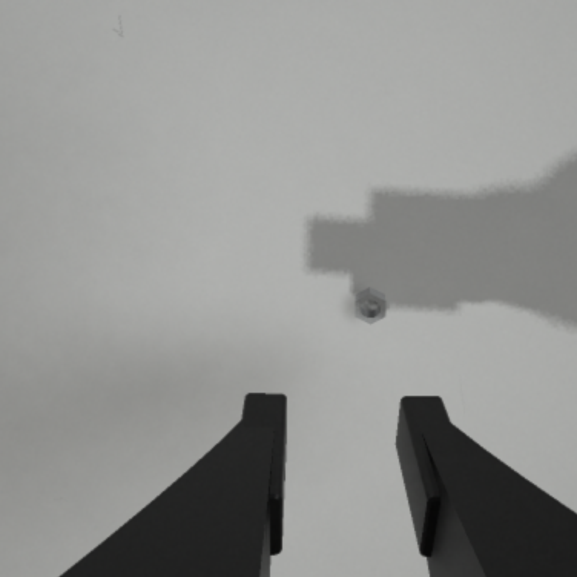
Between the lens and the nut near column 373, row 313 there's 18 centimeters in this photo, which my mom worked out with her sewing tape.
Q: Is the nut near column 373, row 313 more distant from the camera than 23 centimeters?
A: no
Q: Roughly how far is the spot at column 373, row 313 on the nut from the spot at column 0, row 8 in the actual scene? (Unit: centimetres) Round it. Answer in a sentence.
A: It comes to 14 centimeters.
